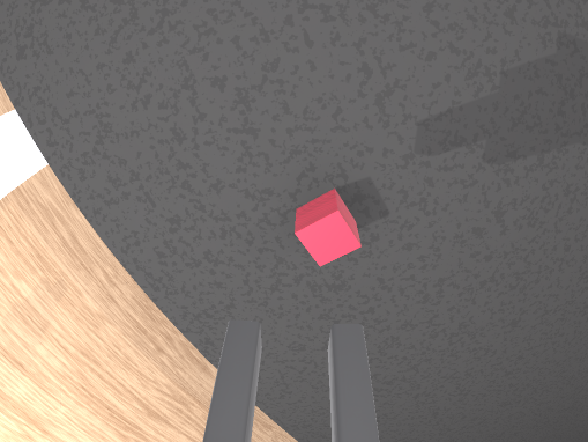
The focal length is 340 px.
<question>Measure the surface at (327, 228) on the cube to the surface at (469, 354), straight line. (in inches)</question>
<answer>10.3 in</answer>
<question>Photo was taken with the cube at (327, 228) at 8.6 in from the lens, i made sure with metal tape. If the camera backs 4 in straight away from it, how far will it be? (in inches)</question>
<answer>12.6 in</answer>
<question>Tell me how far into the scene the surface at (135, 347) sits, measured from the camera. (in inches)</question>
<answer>24.7 in</answer>
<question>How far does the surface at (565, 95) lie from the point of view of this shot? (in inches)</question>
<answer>7.4 in</answer>
